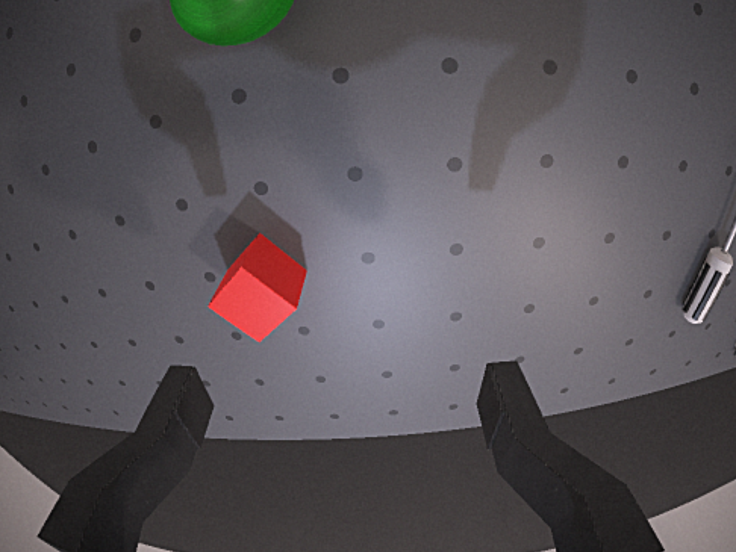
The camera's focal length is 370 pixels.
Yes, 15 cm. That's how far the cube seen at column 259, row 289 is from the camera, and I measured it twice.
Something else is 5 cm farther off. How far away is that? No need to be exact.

Going by the figure you gave, it's 20 cm.

